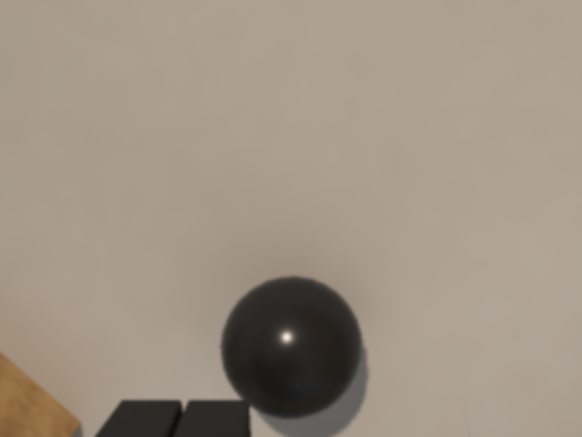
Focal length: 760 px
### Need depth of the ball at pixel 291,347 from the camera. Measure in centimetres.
around 12.9 centimeters

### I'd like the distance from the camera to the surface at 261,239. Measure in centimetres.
around 15.1 centimeters

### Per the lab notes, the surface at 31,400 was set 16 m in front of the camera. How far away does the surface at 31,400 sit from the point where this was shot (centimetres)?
Roughly 16.1 centimeters. The 16 m figure must have the wrong number or unit.

